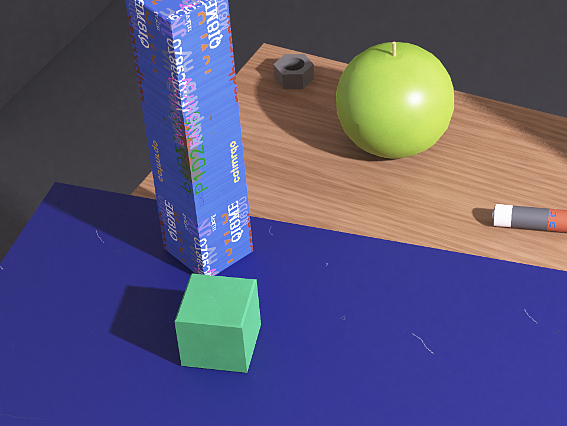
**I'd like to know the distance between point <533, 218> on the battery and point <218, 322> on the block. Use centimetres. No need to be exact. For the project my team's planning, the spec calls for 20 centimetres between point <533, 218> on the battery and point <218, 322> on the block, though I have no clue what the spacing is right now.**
23

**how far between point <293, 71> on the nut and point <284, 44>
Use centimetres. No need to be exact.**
128

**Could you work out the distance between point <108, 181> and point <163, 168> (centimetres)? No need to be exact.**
123

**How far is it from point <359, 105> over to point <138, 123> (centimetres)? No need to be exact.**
127

